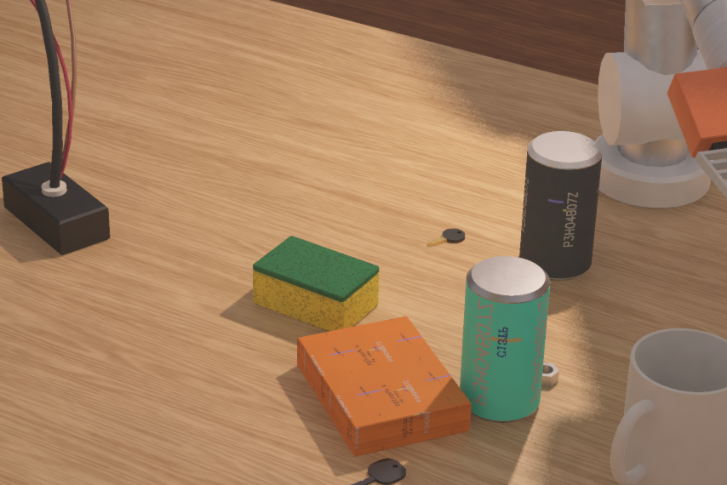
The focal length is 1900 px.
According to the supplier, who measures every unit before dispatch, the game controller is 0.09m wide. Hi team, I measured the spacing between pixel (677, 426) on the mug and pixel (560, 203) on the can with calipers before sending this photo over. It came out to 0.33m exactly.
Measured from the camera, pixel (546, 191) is 1.71m away.
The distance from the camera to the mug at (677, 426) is 1.44m.
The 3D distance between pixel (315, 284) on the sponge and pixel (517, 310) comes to 0.23m.
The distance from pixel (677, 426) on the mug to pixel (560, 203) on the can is 0.33m.
